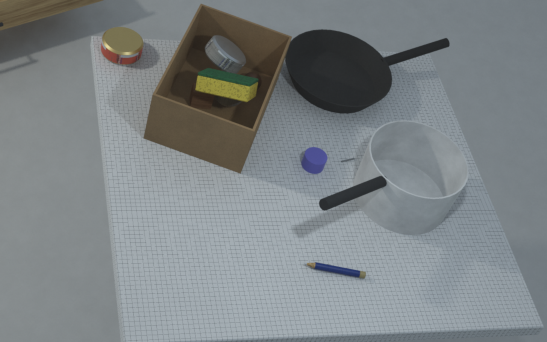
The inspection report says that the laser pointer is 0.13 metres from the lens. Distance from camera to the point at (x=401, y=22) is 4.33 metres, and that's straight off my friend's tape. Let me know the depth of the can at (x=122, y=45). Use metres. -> 2.52
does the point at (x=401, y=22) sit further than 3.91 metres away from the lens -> yep
